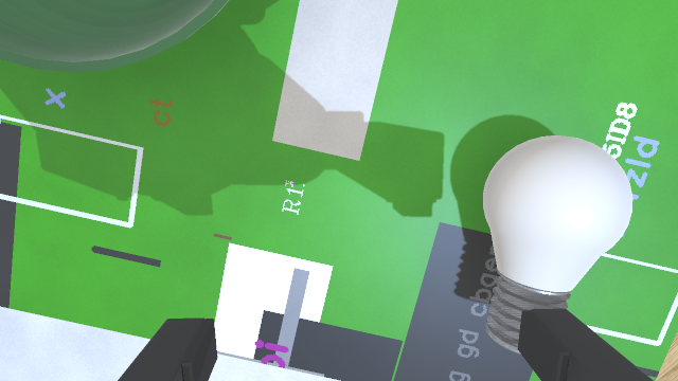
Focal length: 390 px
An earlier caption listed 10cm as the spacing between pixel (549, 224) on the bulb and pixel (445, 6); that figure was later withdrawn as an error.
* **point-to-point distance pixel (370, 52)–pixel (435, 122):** 3.8cm
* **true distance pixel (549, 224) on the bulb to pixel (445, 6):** 9cm
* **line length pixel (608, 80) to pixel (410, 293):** 11.8cm
